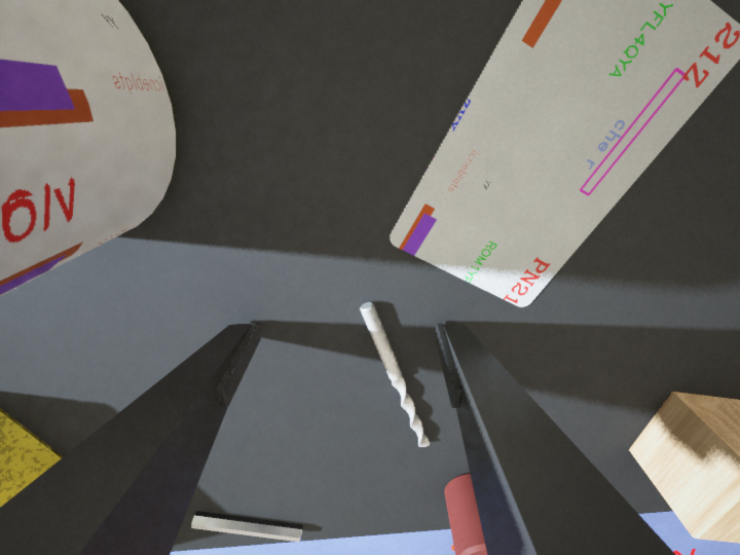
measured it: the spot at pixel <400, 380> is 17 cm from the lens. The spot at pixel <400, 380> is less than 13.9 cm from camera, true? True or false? false
